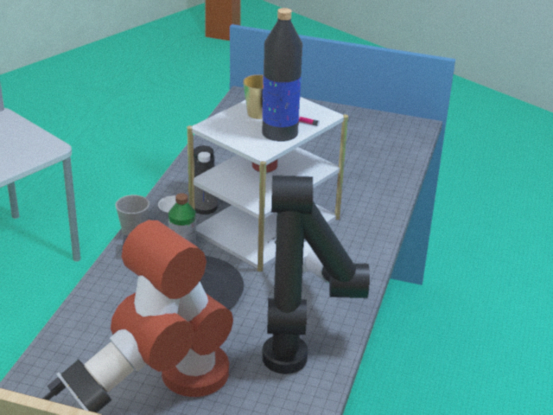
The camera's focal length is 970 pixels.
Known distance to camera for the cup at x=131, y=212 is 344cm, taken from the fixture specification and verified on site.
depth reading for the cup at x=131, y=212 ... 344cm
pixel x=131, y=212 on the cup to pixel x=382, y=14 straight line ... 394cm
